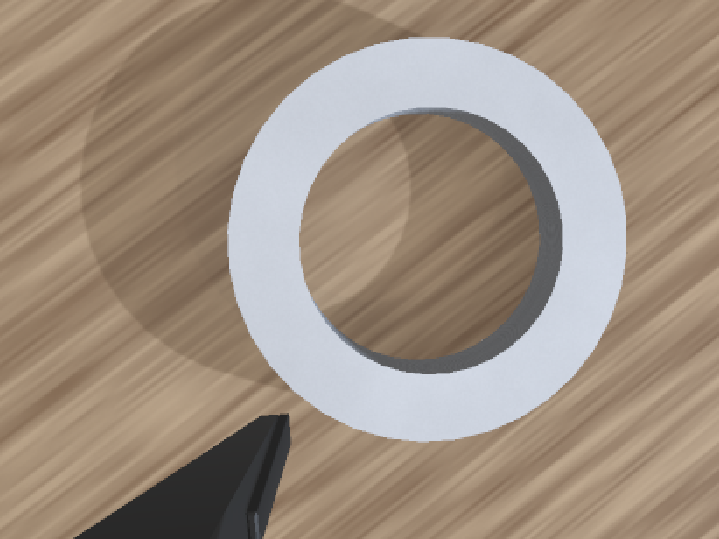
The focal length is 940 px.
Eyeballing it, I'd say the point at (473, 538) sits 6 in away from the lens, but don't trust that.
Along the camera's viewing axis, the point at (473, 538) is 12 in out.
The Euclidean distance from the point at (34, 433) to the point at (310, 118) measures 5 in.
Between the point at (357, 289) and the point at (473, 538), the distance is 3 in.
